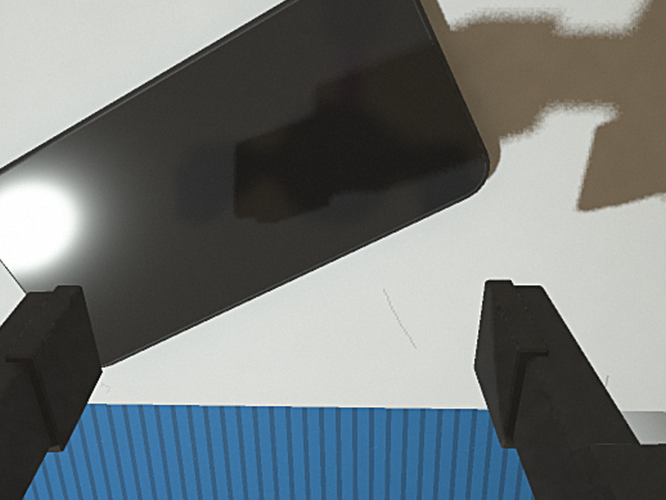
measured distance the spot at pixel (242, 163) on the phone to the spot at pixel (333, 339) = 72 millimetres
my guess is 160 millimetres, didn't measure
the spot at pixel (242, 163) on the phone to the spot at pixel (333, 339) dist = 72 millimetres
